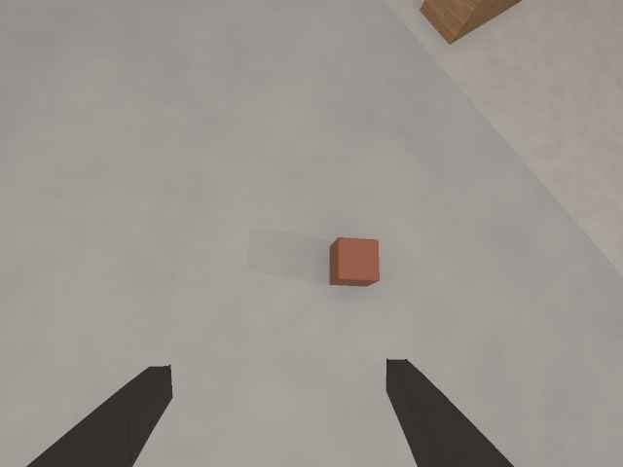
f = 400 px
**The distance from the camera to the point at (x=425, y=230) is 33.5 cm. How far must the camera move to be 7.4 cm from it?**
26.1 cm

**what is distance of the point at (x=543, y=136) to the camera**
137.7 cm

